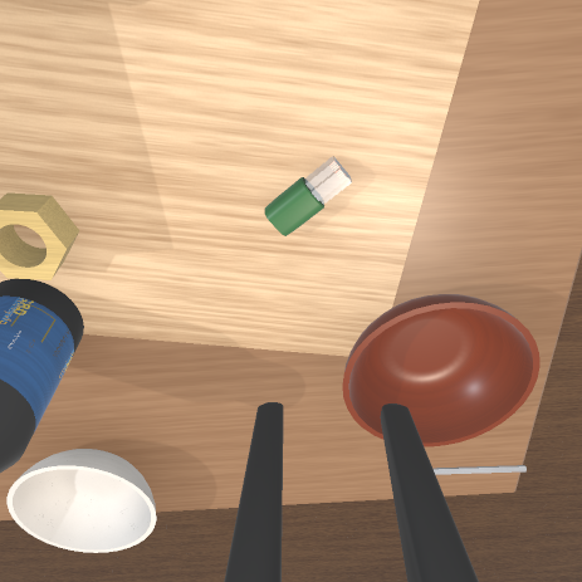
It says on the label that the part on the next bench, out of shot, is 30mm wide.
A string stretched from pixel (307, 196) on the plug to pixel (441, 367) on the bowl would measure 123mm.
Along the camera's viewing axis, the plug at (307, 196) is 208mm out.
